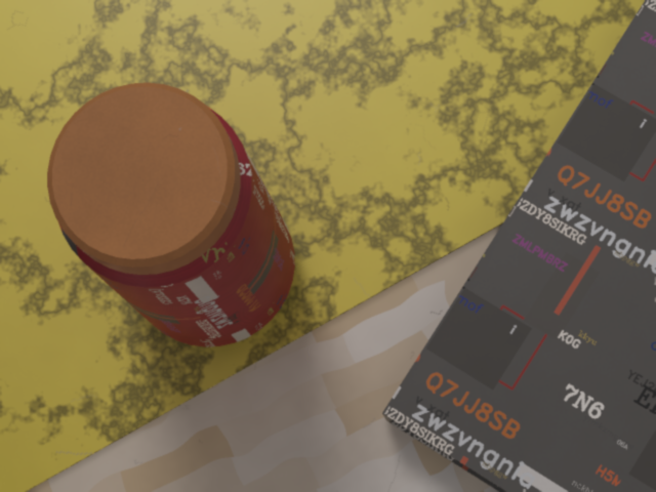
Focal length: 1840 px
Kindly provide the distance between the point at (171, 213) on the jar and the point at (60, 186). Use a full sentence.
Going straight from the point at (171, 213) on the jar to the point at (60, 186) covers 3.5 cm.
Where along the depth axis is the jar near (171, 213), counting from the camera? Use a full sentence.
The distance from the camera to the jar near (171, 213) is 54.1 cm.
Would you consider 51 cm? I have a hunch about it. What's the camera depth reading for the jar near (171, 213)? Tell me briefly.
The jar near (171, 213) sits 54.1 cm from the camera.
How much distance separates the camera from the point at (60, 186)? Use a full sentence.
The distance between the lens and the point at (60, 186) is 54.6 cm.
